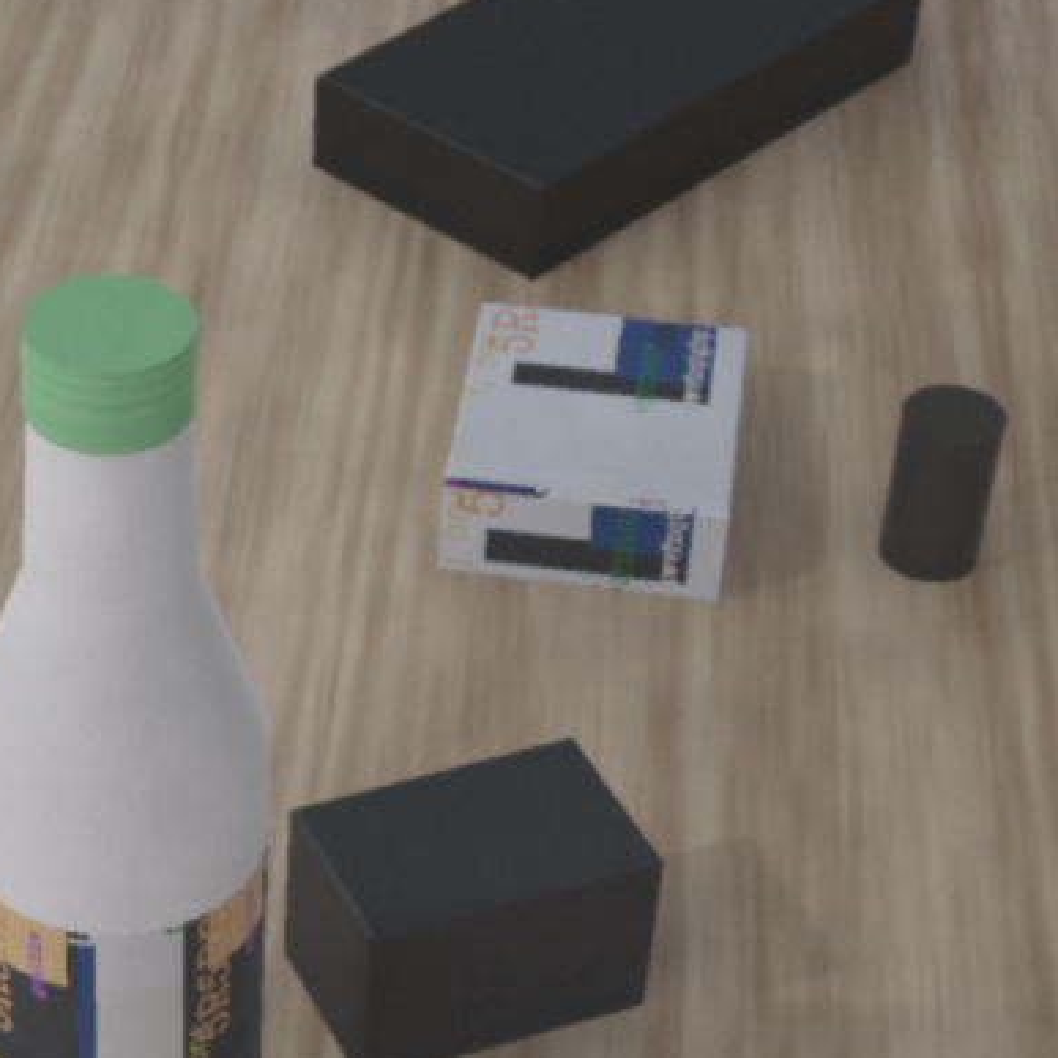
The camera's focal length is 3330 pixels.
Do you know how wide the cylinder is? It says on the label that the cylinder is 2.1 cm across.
2.1 cm
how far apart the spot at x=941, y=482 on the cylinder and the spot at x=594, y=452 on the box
around 7.3 cm
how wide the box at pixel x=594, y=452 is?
around 6 cm
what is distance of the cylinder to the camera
around 70.3 cm
